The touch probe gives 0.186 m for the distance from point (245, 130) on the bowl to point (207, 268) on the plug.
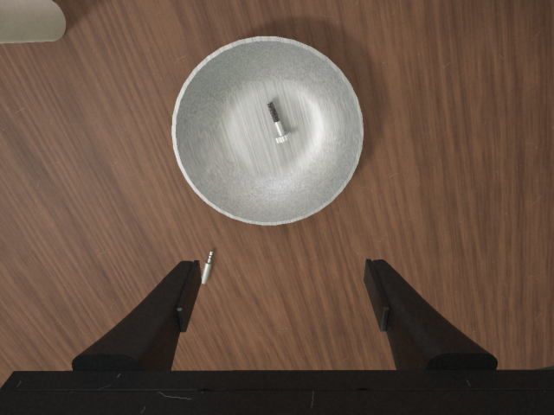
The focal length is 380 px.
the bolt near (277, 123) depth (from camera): 0.398 m
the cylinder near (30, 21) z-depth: 0.32 m
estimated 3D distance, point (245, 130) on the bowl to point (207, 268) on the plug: 0.186 m
